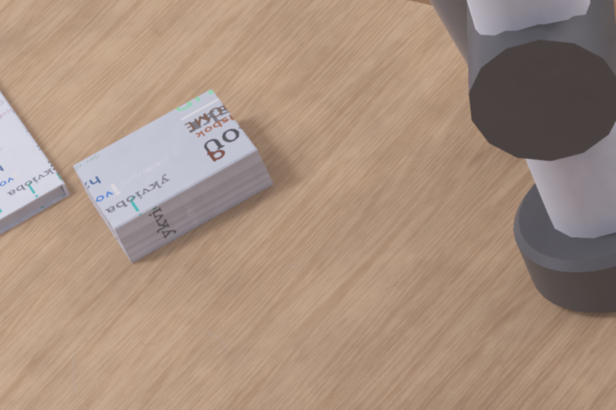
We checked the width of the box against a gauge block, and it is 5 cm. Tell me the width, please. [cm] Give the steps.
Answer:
True size: about 5.0 cm (from the question)
No estimate is needed, so the answer is 5.0 cm.
